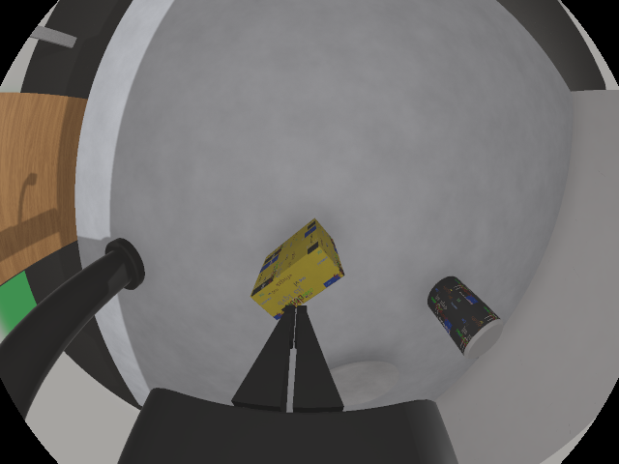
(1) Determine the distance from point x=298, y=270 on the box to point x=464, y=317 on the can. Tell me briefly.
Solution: I'd say 21.5 cm.
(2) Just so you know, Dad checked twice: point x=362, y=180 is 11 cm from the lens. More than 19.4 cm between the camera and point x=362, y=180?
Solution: no
